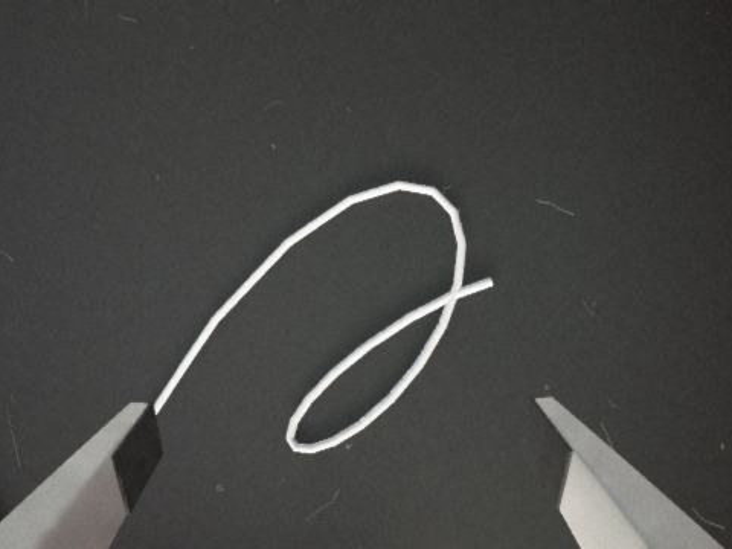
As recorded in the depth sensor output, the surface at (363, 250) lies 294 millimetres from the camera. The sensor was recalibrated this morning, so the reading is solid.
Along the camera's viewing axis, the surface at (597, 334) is 263 millimetres out.
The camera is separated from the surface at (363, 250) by 294 millimetres.
